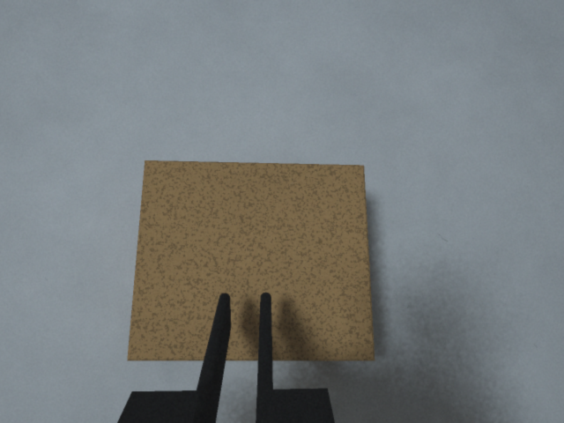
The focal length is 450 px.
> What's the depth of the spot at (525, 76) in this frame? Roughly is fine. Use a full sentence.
In camera coordinates, the spot at (525, 76) has a depth of 27 cm.
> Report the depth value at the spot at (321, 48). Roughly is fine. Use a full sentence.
The depth of the spot at (321, 48) is 27 cm.
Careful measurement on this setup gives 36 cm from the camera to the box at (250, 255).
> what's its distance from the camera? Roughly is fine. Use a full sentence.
The camera depth at the box at (250, 255) is 36 cm.
